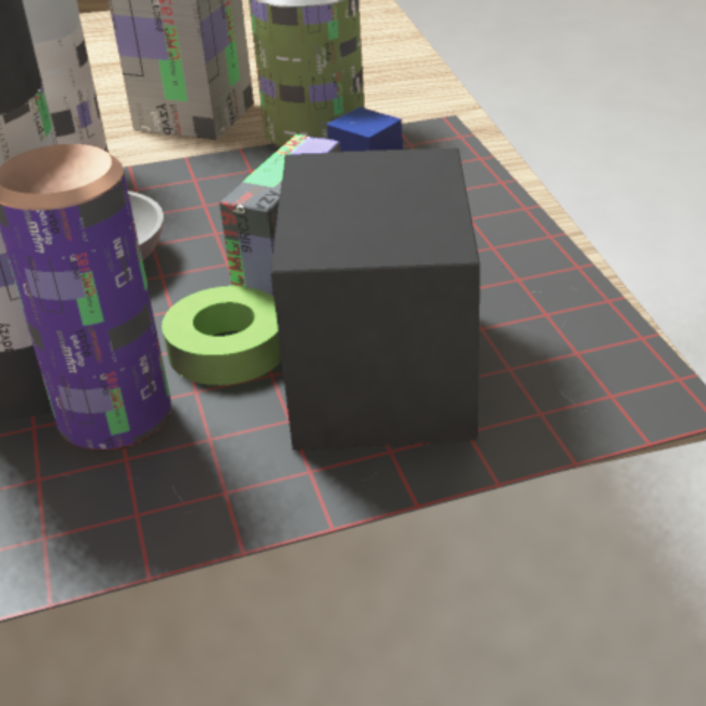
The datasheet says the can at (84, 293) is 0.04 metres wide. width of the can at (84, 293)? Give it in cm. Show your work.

Actual size = 4.0 cm (from the question)
No estimate is needed, so the answer is 4.0 cm.
